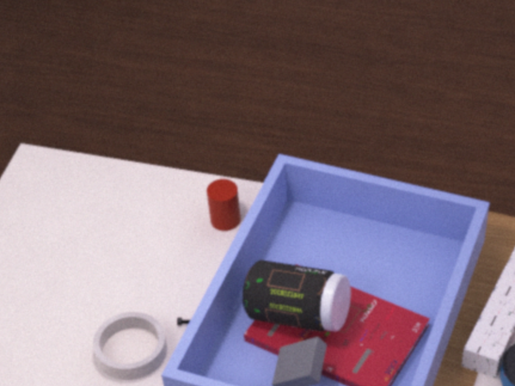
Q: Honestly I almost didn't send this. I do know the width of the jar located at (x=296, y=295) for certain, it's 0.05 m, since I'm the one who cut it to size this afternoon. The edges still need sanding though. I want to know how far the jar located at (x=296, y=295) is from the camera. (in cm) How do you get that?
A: Physical span ≈ 5.0 cm (your figure)
Endpoints: (291, 325), (301, 267)
Span in the image = √((301 - 291)² + (325 - 267)²) = 59 px
Focal length ≈ 1150 px
Distance = focal length · physical span / span in the image = 1150 · 5.0 / 59 = 97.5 cm
